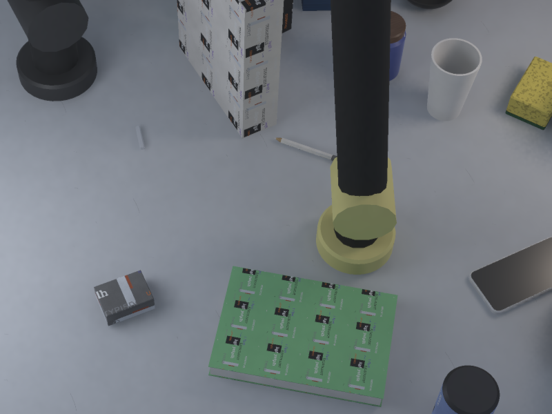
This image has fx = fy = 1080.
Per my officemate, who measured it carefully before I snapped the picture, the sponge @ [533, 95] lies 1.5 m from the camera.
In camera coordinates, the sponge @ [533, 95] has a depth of 1.5 m.
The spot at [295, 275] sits 1.4 m from the camera.
